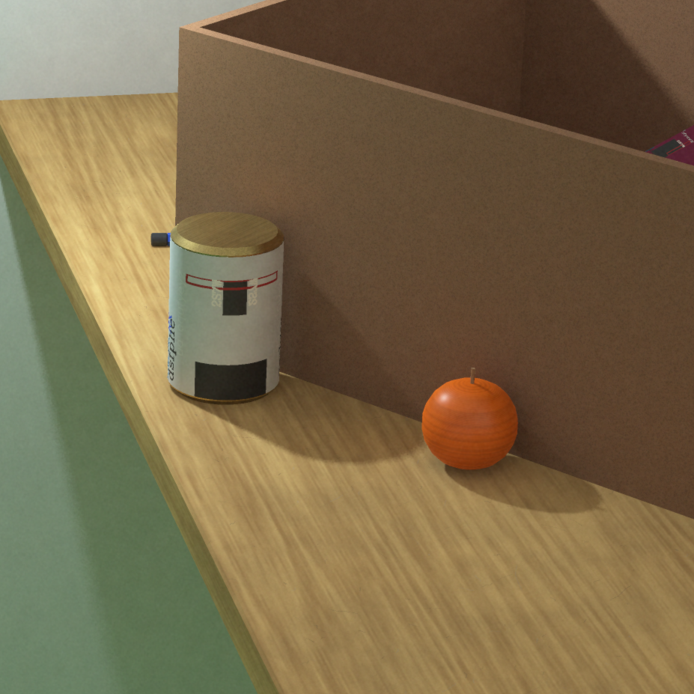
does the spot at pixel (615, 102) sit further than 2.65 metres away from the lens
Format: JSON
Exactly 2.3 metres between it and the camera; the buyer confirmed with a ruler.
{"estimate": false}
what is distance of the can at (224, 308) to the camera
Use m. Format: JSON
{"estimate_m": 1.97}
